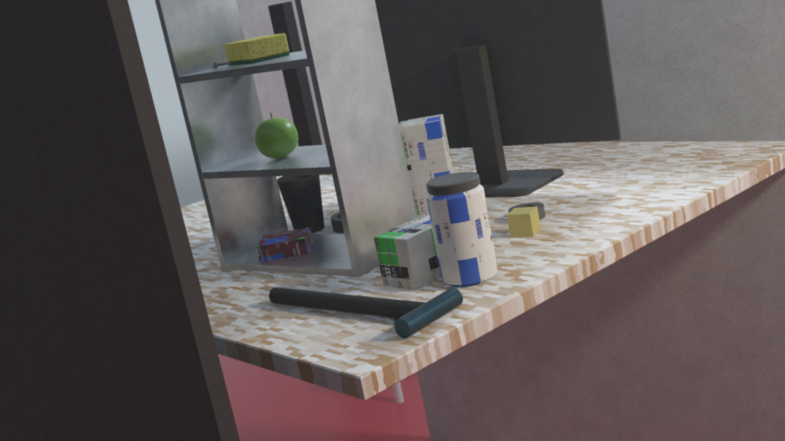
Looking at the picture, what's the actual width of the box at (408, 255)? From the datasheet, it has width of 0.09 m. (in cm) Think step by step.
Real size ~ 9.0 cm (as stated)
Answer: 9.0 cm
